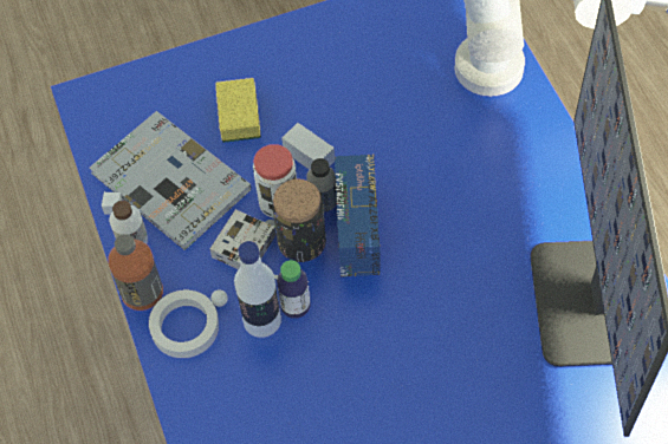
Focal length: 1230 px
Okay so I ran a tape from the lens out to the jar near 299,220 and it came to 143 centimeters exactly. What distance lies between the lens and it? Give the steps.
Depth ≈ 143.0 cm (given)
No estimate is needed, so the answer is 143.0 cm.
